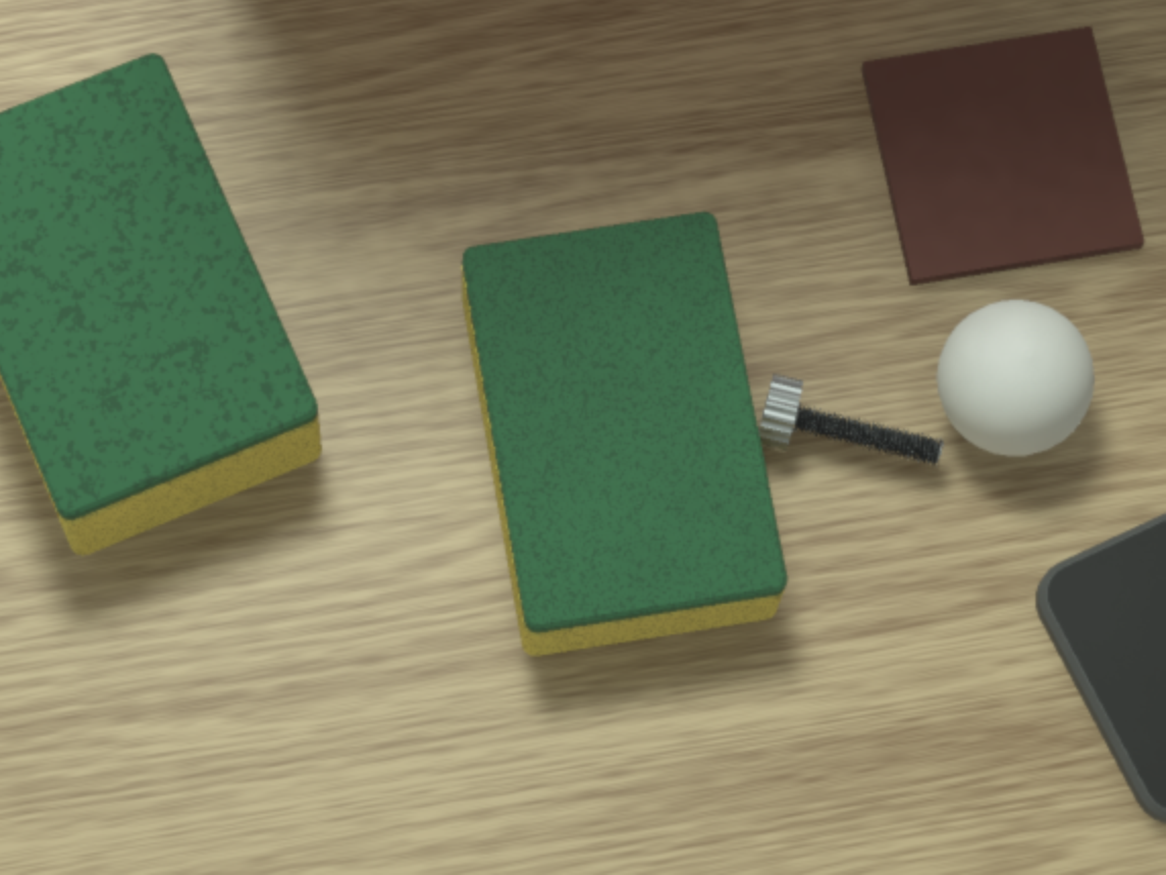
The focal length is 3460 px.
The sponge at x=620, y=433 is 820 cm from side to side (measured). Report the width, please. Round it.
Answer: It looks closer to 7 cm, so I'd double-check that 820 cm.
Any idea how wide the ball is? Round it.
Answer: 4 cm
